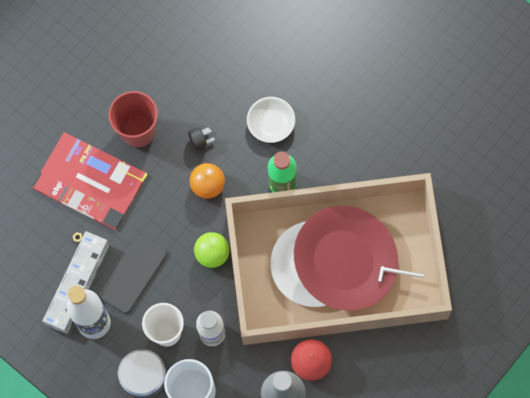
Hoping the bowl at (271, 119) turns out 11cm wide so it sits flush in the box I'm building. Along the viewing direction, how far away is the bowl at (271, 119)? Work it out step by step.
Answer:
Actual span ≈ 9.0 cm
Edges: (247, 119), (294, 119)
Span in pixels = 294 - 247 = 47 px
Focal length ≈ 1570 px
Depth = focal length · actual span / span in pixels = 1570 · 9.0 / 47 = 300.6 cm
